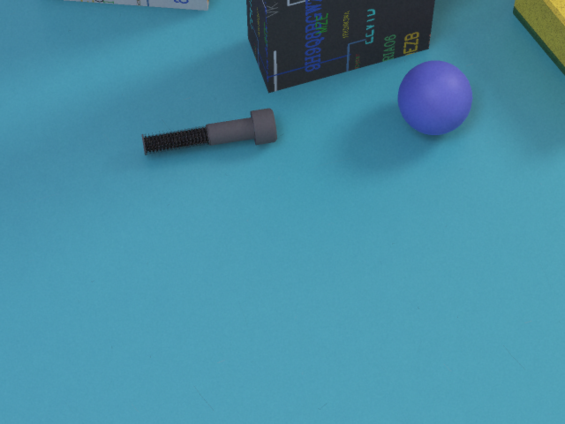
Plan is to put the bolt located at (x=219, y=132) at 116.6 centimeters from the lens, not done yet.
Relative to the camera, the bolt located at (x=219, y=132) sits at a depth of 88.7 centimeters.
